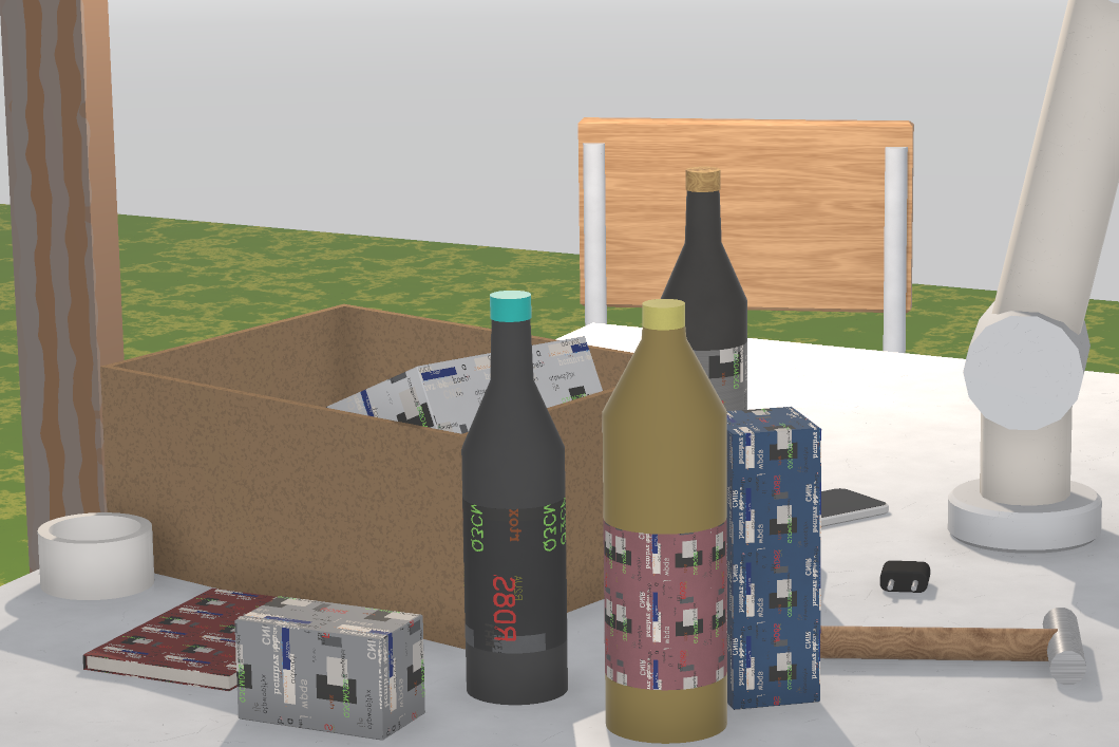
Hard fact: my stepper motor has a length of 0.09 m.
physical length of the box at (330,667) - 0.14 m
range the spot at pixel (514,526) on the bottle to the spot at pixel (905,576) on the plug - 0.43 m
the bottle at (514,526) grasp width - 0.07 m
